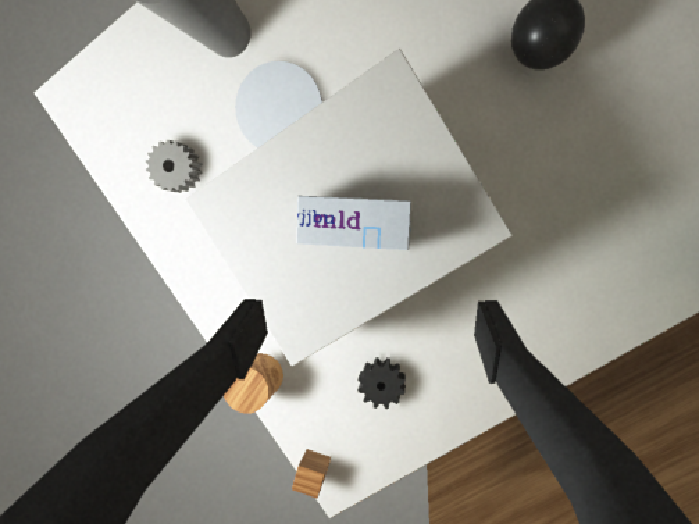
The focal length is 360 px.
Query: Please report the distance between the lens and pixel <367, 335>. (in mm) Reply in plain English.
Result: Pixel <367, 335> sits 392 millimetres from the camera.
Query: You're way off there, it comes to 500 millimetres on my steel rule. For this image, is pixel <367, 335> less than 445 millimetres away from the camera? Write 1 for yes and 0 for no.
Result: 0
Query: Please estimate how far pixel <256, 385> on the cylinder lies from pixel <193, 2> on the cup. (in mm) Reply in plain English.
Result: The direct distance between pixel <256, 385> on the cylinder and pixel <193, 2> on the cup works out to 435 millimetres.
